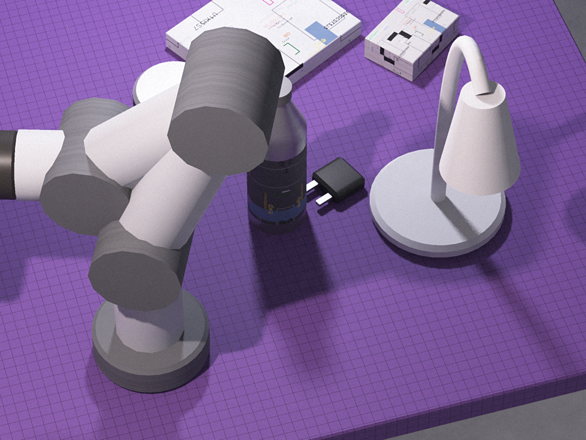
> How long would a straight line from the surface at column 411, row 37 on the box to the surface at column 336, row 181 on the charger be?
approximately 0.21 meters
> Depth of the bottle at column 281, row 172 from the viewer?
approximately 2.38 meters
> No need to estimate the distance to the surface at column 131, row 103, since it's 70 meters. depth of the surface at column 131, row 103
I think there's been a mix-up: it looks like 2.57 meters, not 70 meters.
